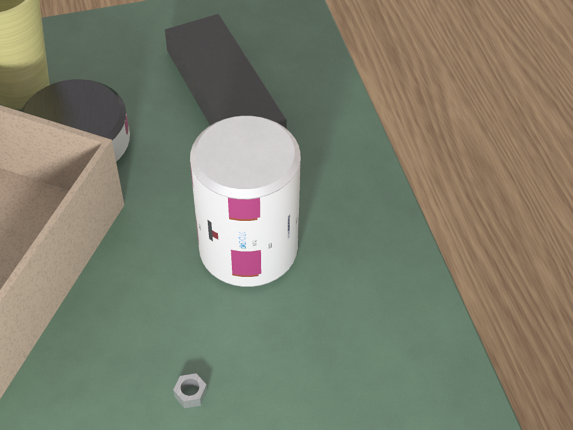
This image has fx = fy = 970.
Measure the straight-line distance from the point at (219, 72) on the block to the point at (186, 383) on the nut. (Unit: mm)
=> around 282mm
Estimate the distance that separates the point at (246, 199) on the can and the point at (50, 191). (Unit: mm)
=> around 209mm
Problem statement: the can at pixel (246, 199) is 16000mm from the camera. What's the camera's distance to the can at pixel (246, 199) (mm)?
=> I think there's been a mix-up: it looks like 627mm, not 16000mm.
